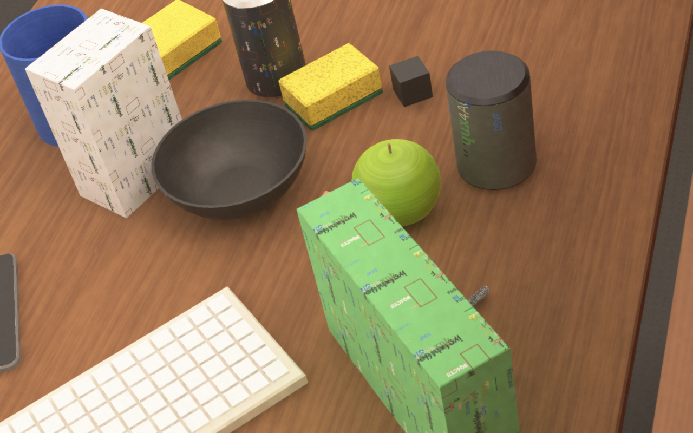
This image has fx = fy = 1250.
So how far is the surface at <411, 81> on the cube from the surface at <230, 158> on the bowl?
19.4cm

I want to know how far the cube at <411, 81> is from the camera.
123cm

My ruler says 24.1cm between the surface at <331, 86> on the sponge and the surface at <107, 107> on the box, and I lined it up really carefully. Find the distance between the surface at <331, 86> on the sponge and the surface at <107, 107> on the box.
24.1cm

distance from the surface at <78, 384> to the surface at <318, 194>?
30.4cm

